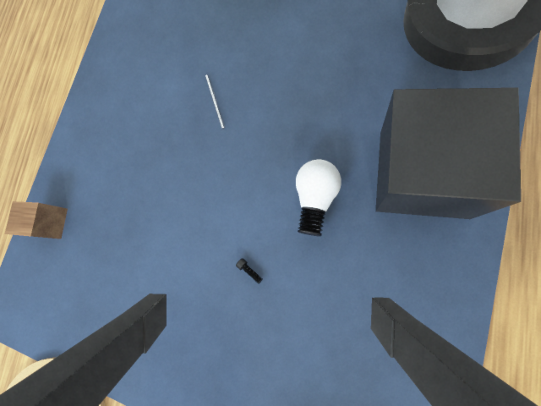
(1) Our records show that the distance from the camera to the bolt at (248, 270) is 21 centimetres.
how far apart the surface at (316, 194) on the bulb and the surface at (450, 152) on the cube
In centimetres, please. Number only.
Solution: 7.5
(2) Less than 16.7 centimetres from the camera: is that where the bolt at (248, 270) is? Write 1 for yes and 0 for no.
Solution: 0
